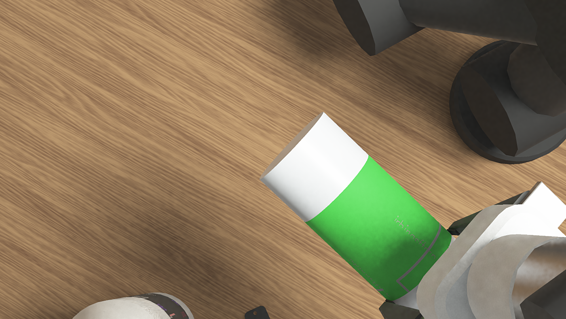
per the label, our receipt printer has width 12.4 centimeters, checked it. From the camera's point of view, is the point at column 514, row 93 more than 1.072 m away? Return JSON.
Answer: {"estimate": false}
